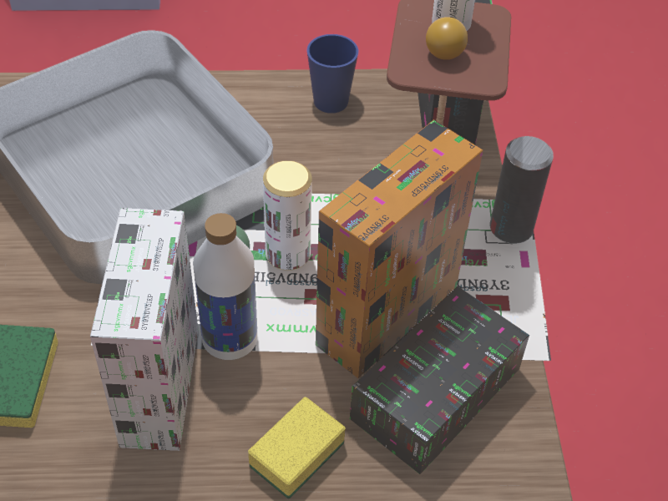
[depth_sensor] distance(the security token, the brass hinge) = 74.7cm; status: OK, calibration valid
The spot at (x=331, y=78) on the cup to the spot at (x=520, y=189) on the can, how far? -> 30.4cm
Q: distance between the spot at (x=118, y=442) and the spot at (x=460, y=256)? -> 41.7cm
